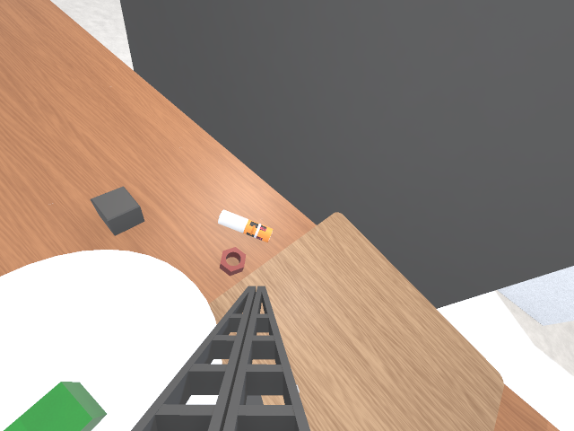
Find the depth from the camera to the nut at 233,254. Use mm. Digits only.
275
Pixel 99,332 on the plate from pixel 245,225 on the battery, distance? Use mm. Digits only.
162
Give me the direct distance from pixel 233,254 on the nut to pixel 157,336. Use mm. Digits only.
102
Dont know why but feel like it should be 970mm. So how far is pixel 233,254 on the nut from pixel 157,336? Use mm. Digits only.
102
